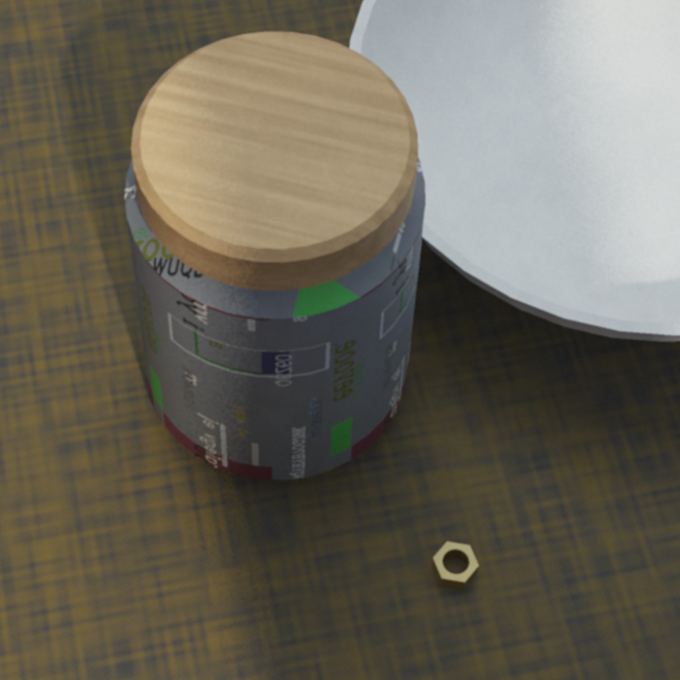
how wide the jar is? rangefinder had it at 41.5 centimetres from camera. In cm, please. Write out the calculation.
Depth = 41.5 cm (given)
Endpoints: (133, 273), (421, 237)
Span in pixels = √((421 - 133)² + (273 - 237)²) = 290 px
Focal length ≈ 1850 px
Physical span = depth × span in pixels / focal length = 41.5 × 290 / 1850 = 6.5 cm
